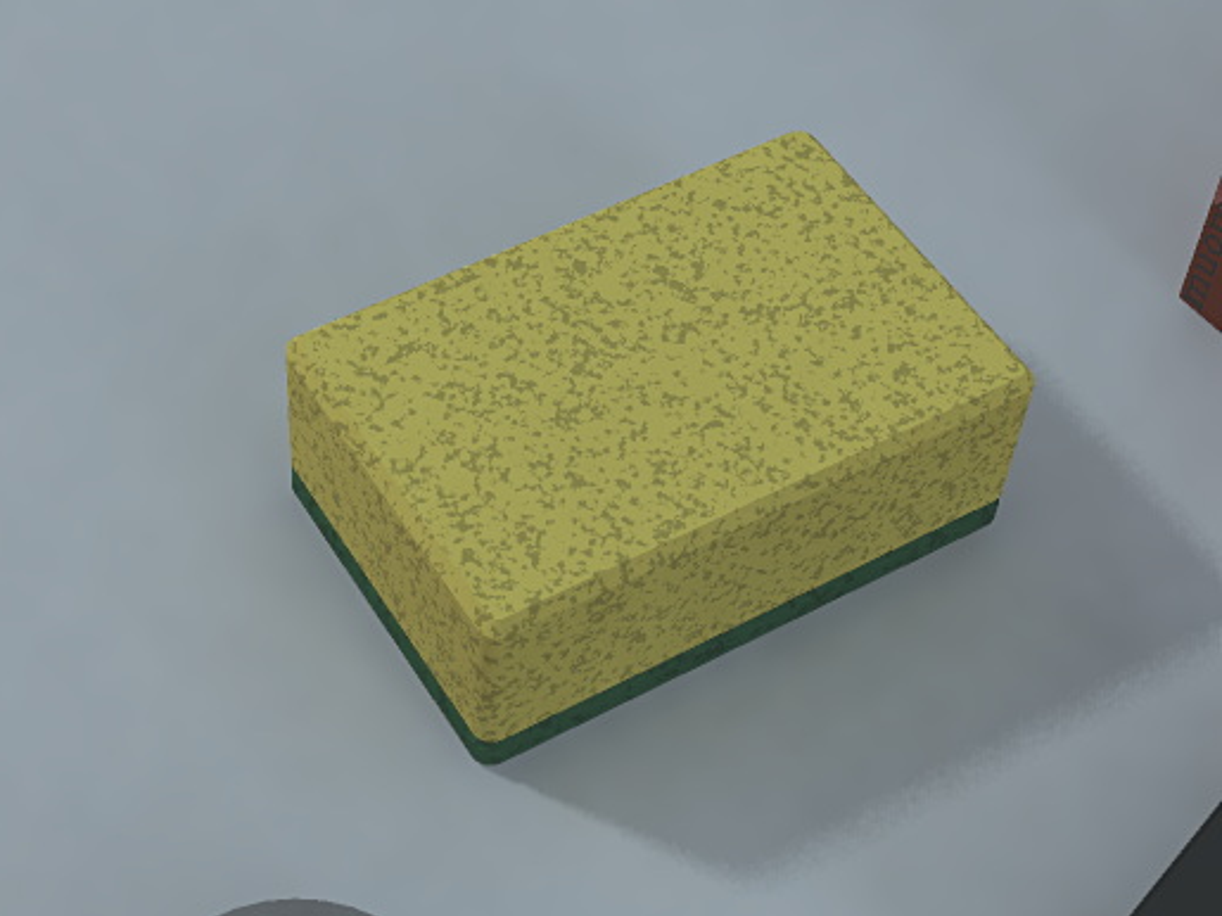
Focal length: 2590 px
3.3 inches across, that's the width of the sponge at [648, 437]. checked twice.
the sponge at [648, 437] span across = 3.3 inches.
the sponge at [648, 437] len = 4.8 inches.
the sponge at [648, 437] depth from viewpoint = 17.8 inches.
